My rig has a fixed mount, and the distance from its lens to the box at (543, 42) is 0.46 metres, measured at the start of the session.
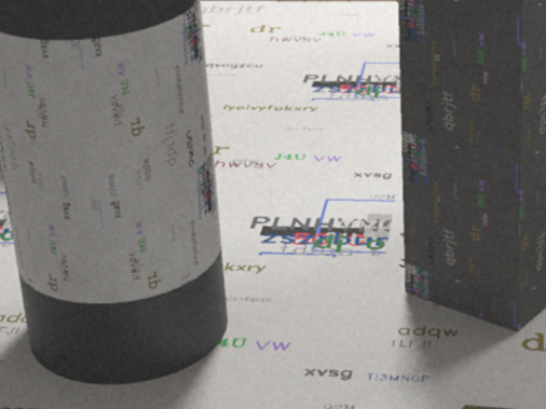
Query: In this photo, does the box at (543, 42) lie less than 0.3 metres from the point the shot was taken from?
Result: no
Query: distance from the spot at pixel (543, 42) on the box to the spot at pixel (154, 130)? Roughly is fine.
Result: Straight line: 0.12 metres.
